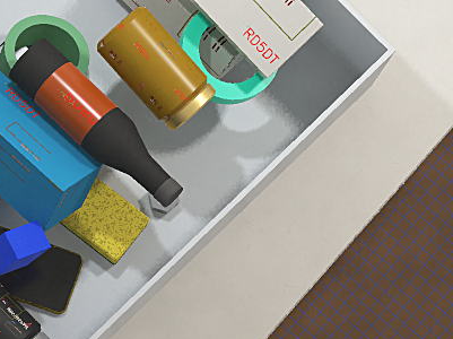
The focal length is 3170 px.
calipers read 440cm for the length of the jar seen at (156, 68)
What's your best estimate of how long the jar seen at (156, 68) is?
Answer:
440cm can't be right. It looks like about 13cm.
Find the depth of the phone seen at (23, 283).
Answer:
365cm.
